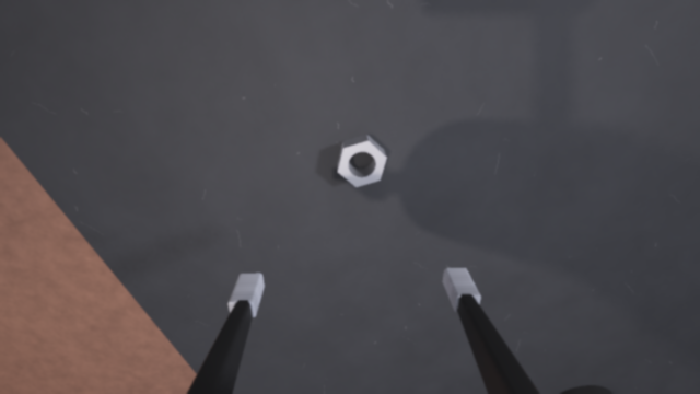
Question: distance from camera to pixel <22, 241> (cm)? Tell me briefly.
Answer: 120.3 cm or so.

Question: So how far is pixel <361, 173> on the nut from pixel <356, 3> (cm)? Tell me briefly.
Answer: Roughly 11.3 cm.

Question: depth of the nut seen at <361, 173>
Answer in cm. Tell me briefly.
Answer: I'd say 25.9 cm.

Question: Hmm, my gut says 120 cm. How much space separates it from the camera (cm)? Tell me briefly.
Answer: Its depth is about 25.9 cm.

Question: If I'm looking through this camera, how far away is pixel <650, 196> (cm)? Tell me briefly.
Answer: Pixel <650, 196> sits about 28.7 cm away.

